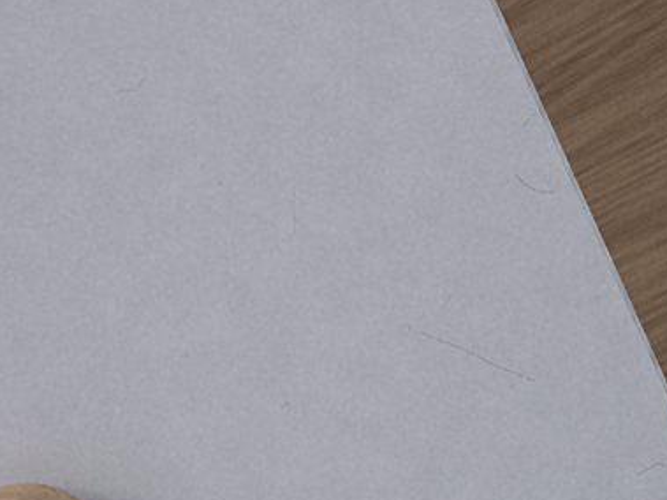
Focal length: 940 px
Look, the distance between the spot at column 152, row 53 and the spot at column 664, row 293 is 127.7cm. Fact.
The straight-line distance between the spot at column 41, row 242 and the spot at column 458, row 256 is 13.1cm.
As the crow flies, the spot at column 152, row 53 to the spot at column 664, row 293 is 127.7cm.
